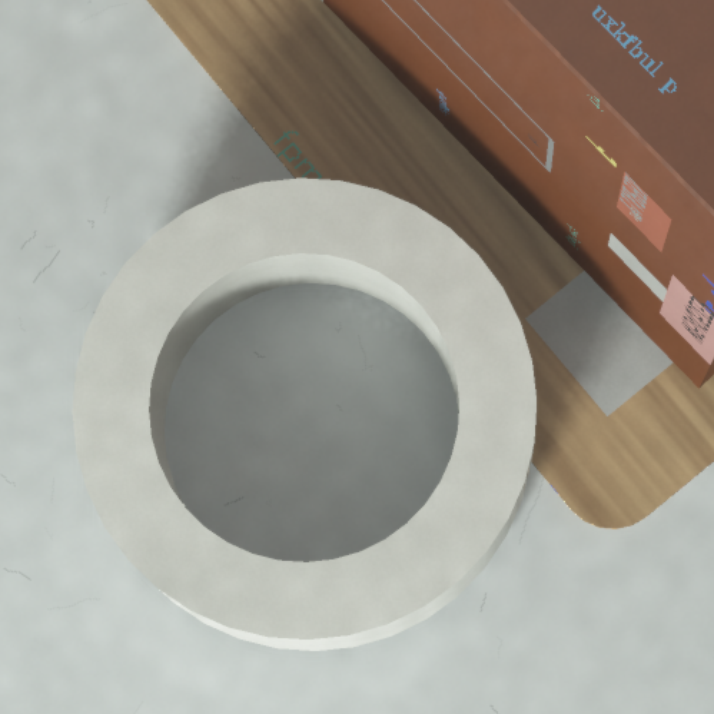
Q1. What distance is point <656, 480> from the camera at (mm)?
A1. About 971mm

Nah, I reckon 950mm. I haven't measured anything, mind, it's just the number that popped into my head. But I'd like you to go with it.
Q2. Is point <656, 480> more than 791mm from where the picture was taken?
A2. Yes

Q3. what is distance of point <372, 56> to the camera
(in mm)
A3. About 987mm

